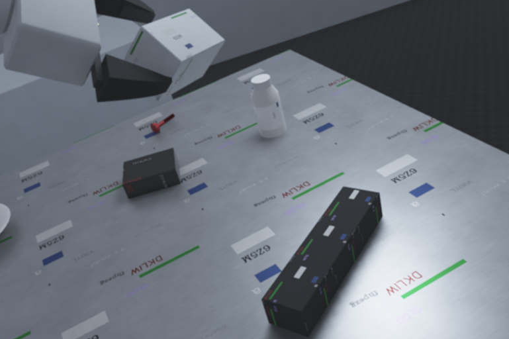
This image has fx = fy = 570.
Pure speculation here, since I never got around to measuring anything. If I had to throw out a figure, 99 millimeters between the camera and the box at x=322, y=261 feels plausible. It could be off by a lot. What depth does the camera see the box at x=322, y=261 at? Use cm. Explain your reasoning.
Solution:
Actual size ≈ 6.0 cm
Opposite edges: (301, 243), (347, 272)
Size in the image = √((347 − 301)² + (272 − 243)²) = 54 px
Depth = focal length × actual size / size in the image = 570 × 6.0 / 54 = 63.3 cm
